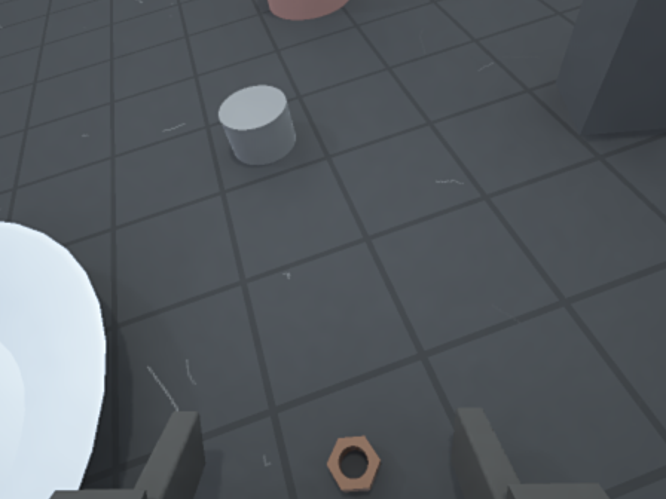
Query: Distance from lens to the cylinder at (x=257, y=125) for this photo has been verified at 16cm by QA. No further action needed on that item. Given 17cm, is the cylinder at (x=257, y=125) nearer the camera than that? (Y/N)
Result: Y
